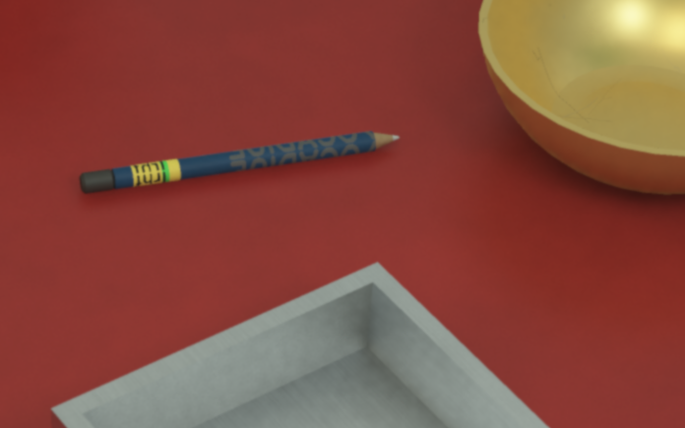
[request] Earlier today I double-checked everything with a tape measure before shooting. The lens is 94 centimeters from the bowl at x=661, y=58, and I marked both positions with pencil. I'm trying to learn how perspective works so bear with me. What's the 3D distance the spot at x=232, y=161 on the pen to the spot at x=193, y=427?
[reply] 13 centimeters
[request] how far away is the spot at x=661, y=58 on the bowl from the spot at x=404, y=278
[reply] 16 centimeters
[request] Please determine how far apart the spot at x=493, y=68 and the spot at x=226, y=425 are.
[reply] Straight line: 17 centimeters.
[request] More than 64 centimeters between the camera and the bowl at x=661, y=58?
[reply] yep
